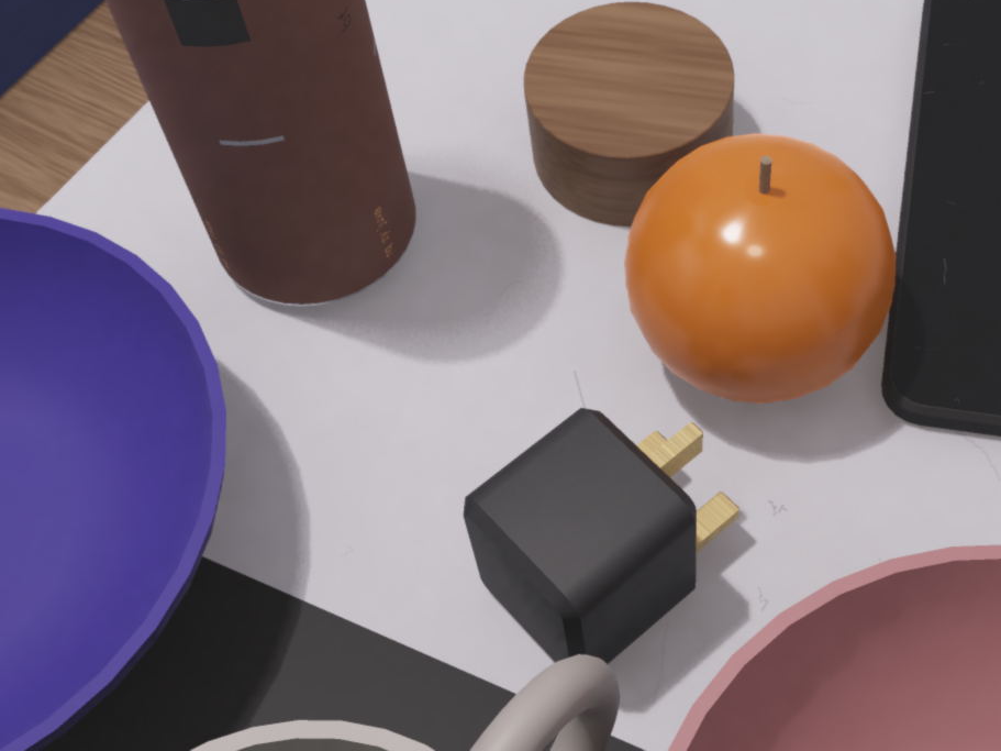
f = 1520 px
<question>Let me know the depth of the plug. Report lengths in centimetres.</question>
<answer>Roughly 31 cm.</answer>
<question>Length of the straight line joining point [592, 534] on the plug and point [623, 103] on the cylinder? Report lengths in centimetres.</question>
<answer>roughly 13 cm</answer>
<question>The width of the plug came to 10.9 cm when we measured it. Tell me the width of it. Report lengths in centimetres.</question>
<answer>10.9 cm wide.</answer>
